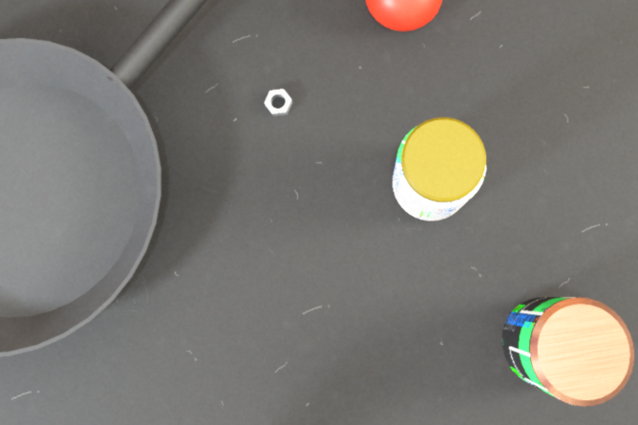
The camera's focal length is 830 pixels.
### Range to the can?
The depth is 525 mm.

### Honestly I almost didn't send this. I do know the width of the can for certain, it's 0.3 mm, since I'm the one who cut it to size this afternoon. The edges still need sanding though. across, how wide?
0.3 mm can't be right. It looks like about 64 mm.

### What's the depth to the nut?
Its depth is about 682 mm.

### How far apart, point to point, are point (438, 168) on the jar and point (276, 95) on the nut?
It comes to 187 mm.

